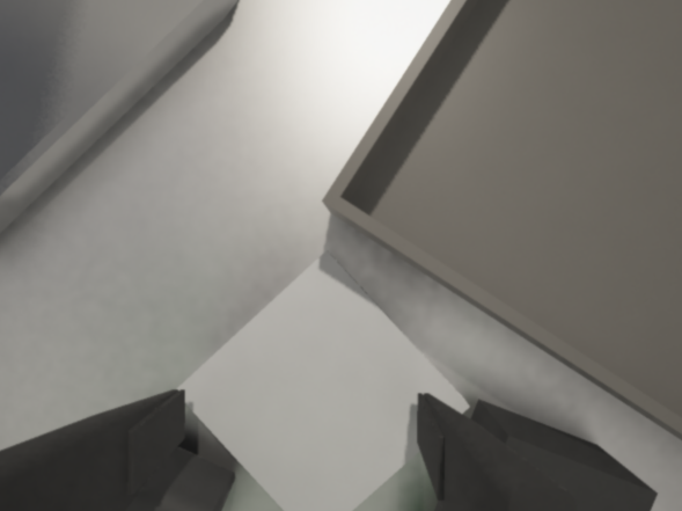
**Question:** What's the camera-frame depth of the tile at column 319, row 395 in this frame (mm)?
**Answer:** 137 mm

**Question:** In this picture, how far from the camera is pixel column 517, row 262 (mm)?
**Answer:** 138 mm

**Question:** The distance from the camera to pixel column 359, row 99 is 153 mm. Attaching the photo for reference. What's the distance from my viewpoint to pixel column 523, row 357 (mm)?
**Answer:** 152 mm

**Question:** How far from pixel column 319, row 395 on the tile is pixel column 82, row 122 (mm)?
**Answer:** 149 mm

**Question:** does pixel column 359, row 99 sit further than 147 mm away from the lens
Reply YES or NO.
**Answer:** YES

